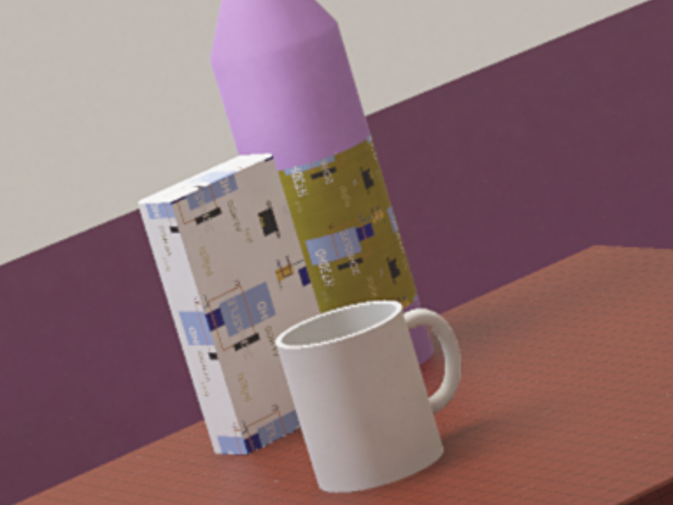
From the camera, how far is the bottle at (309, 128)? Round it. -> 2.3 m
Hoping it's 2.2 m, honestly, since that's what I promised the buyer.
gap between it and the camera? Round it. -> 2.3 m
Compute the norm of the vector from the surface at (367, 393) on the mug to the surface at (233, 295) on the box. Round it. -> 0.2 m
